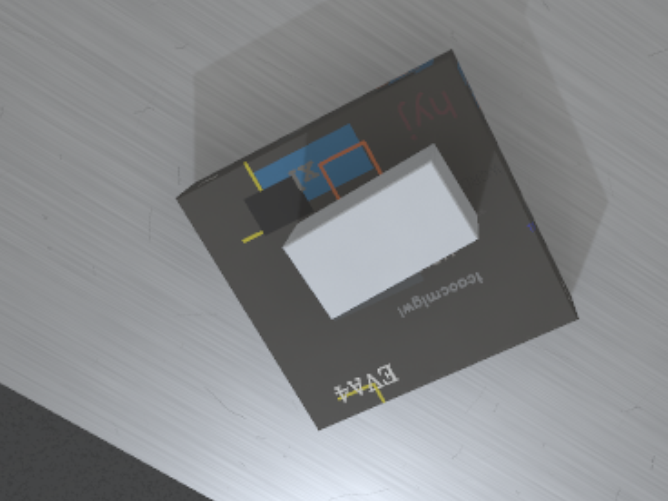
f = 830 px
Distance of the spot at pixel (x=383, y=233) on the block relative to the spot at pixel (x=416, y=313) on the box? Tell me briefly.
The distance is about 6.2 cm.
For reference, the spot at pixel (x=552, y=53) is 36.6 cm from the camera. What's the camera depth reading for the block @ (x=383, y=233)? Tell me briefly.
The depth is 33.7 cm.
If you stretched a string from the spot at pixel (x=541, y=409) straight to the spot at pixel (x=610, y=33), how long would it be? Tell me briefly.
It comes to 19 cm.
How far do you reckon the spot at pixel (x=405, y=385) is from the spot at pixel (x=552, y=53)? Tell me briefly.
16.9 cm
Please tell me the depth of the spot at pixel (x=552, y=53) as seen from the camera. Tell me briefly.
I'll go with the given 36.6 cm.
